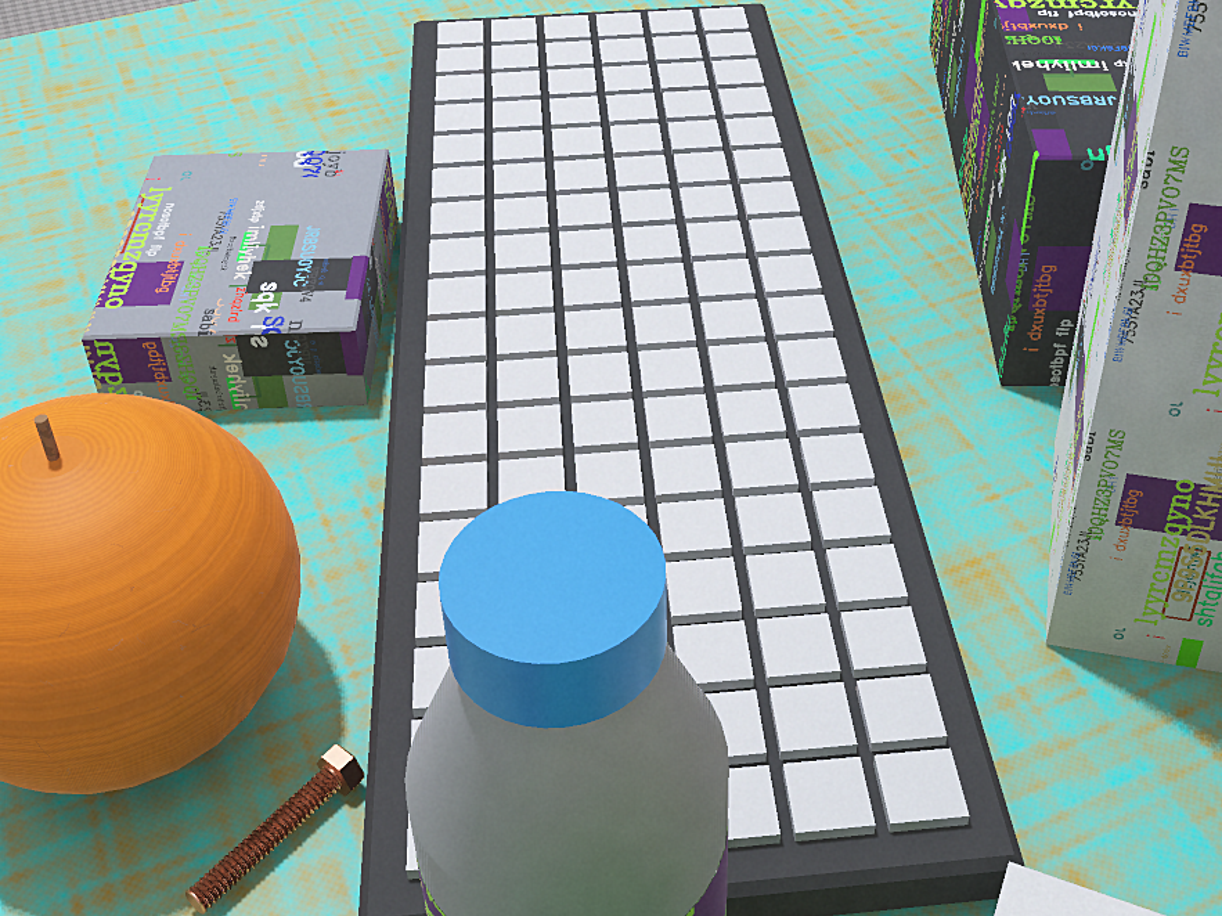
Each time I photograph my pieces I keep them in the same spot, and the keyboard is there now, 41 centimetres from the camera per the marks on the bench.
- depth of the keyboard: 41 centimetres
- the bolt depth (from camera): 32 centimetres
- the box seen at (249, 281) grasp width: 8 centimetres
